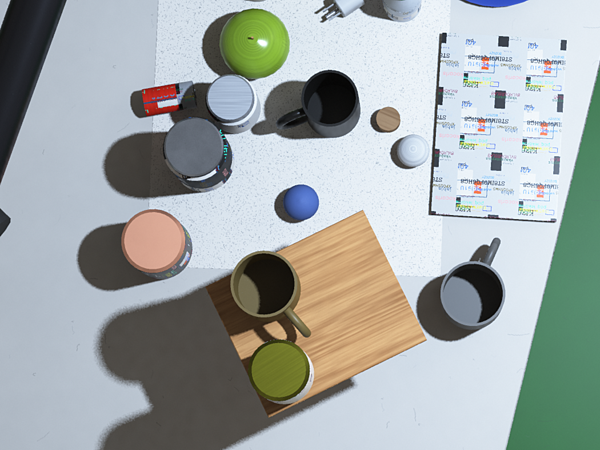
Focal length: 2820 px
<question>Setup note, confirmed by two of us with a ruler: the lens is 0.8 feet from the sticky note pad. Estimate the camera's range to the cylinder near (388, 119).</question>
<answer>11 feet</answer>
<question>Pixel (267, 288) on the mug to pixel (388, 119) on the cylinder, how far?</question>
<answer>1.1 feet</answer>
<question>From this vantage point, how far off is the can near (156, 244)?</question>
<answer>10.7 feet</answer>
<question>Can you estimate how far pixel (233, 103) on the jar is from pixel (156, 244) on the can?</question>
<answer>0.6 feet</answer>
